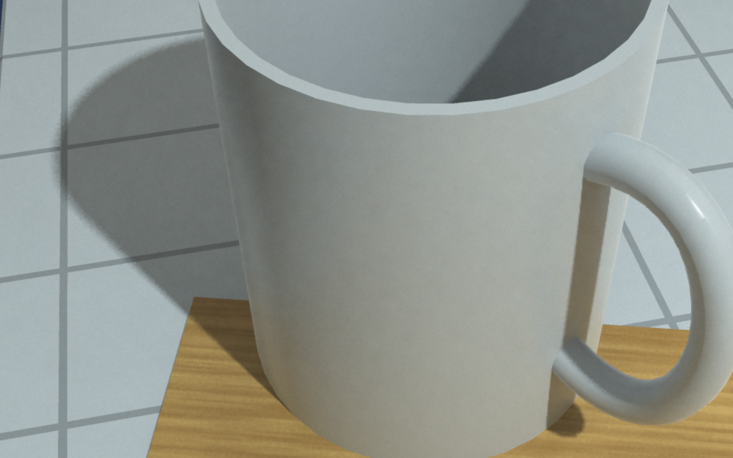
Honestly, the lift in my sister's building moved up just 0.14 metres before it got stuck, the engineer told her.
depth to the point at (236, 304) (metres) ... 0.3
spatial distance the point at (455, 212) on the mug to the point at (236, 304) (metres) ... 0.11
